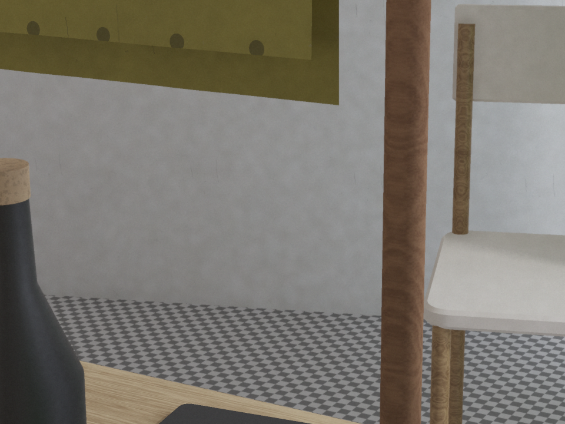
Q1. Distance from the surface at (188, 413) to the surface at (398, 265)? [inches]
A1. ~13.9 in

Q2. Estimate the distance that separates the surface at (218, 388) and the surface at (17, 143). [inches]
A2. Close to 34.6 in.

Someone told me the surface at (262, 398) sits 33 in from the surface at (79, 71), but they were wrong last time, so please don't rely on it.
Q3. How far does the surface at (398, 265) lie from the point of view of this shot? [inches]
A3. Approximately 32.9 in.

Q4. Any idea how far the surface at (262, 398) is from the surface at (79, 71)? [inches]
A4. Looks like 79.2 in.

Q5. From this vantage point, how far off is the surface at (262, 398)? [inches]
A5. It's about 114.5 in away.

